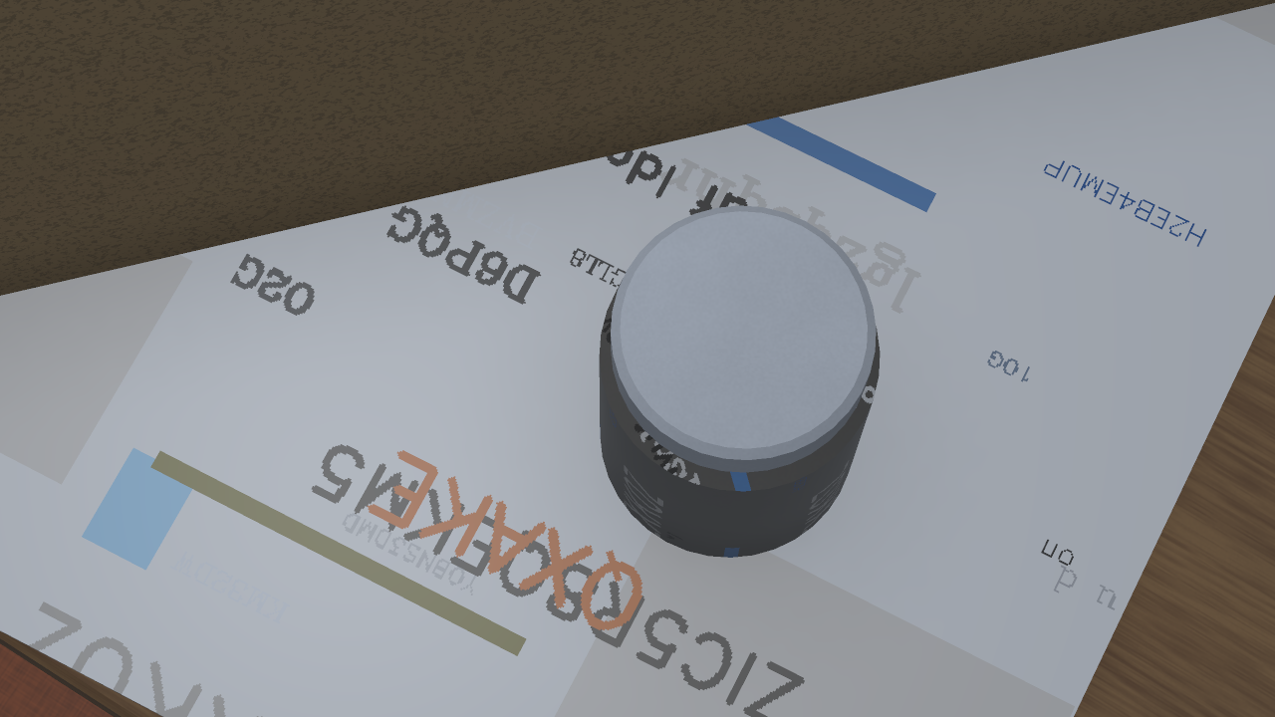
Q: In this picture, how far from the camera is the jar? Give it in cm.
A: approx. 61cm
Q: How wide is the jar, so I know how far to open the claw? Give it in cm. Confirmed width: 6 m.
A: About 6cm, going by the photo. Is 6 m a typo?
